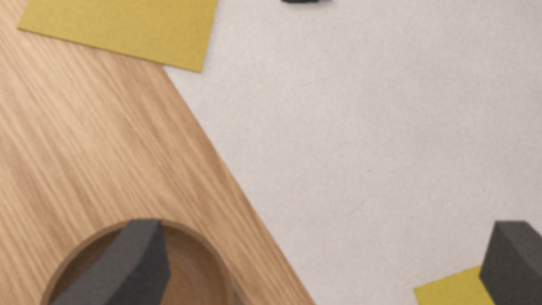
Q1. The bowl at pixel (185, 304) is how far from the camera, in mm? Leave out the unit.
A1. 201

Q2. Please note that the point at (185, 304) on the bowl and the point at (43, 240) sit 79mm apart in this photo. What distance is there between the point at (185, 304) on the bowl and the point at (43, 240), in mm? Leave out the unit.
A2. 79

